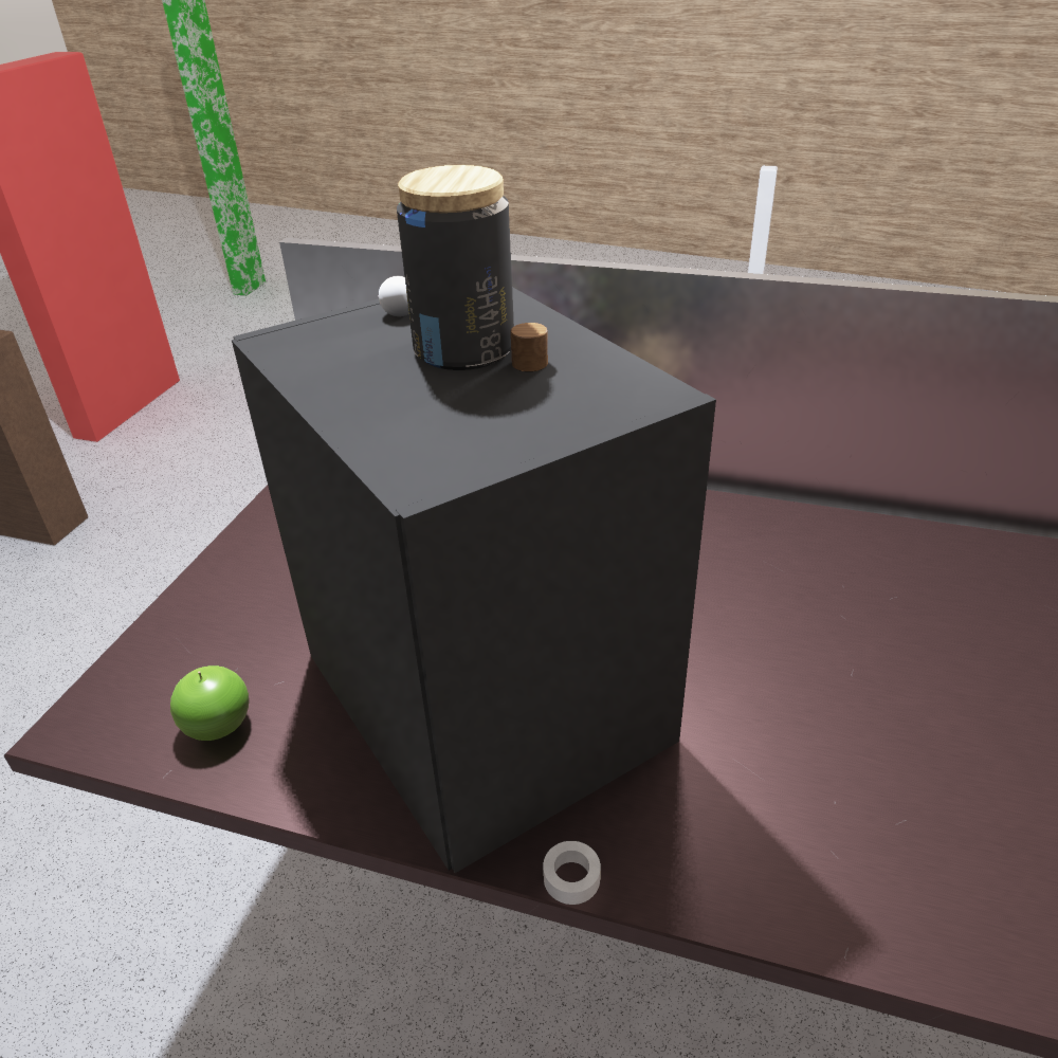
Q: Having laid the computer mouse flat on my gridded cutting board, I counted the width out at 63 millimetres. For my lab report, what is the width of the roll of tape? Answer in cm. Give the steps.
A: Distance from the camera: about 78.5 cm
Endpoints: (544, 872), (599, 872)
Size in the image = 599 - 544 = 55 px
Focal length: about 870 px
Physical size = distance from the camera * size in the image / focal length = 78.5 * 55 / 870 = 5.0 cm
